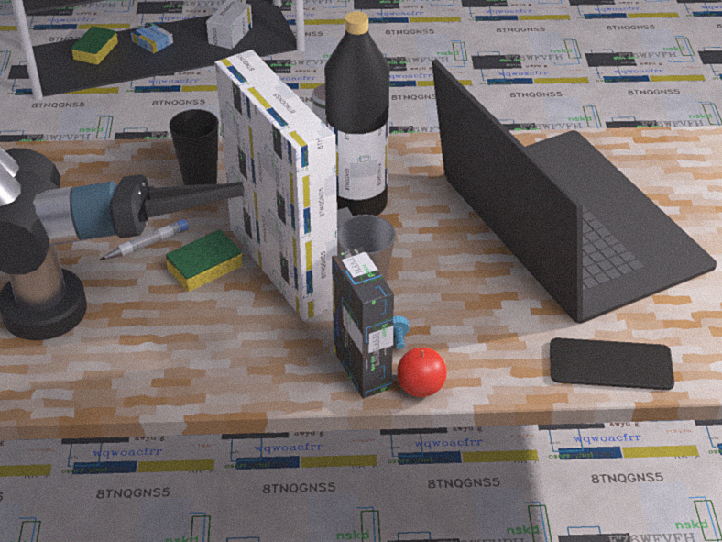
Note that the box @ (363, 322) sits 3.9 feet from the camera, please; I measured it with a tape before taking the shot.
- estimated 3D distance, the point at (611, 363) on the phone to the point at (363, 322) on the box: 0.9 feet.
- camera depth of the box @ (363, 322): 3.9 feet.
